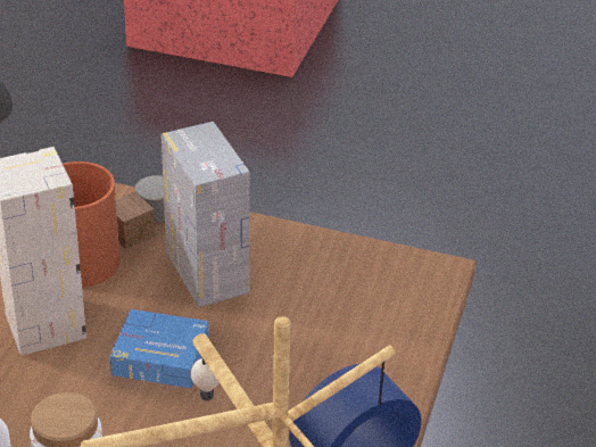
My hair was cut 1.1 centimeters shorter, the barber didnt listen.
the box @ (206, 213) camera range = 134.6 centimeters
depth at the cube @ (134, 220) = 147.7 centimeters
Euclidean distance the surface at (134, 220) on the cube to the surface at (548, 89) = 170 centimeters
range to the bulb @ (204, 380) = 112.7 centimeters
